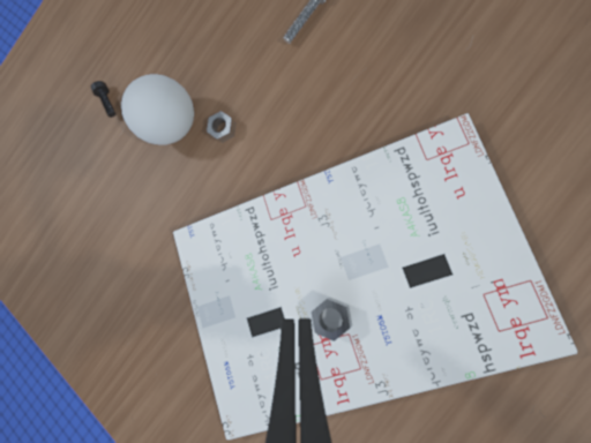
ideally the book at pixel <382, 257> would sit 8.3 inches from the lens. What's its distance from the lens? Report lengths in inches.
7.6 inches
